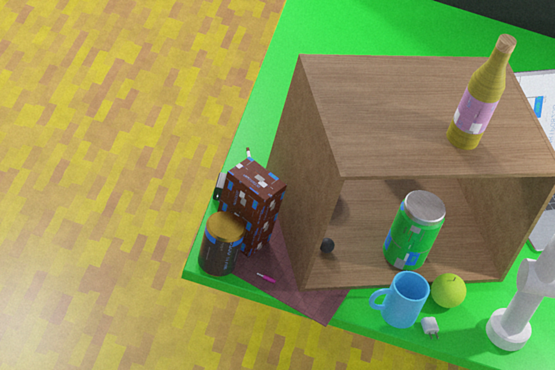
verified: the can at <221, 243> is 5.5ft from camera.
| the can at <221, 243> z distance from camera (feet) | 5.5 |
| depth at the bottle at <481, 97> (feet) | 5.2 |
